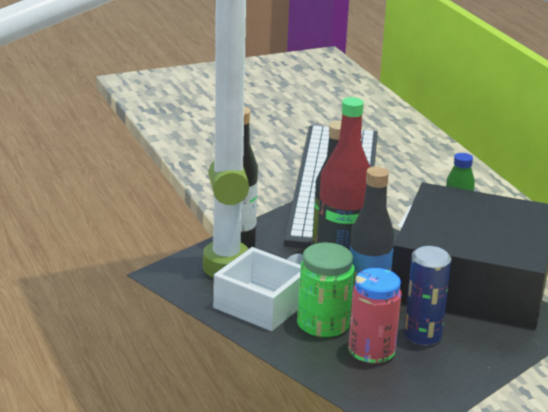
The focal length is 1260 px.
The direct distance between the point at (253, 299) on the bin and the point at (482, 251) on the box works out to 0.34 m.
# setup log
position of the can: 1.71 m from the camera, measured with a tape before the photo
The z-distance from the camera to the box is 1.8 m.
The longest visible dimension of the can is 0.14 m.
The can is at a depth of 1.71 m.
